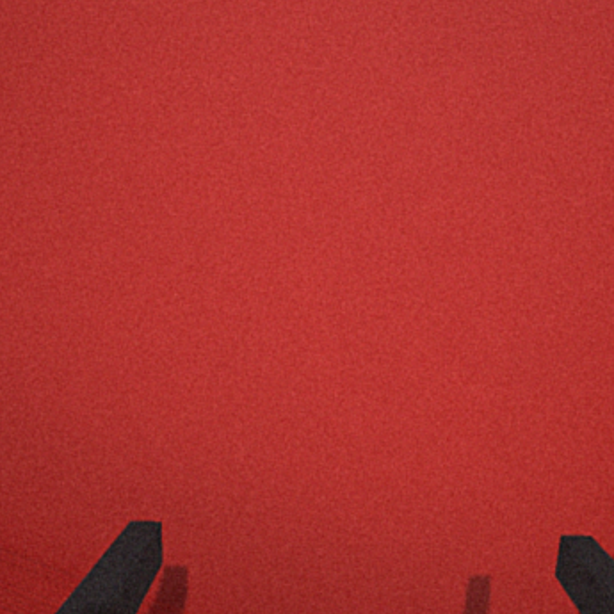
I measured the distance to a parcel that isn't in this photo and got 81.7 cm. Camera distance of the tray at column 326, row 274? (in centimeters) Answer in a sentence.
The tray at column 326, row 274 sits about 18.6 cm away.
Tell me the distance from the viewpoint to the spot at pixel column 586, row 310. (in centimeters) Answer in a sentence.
The depth is 18.3 cm.
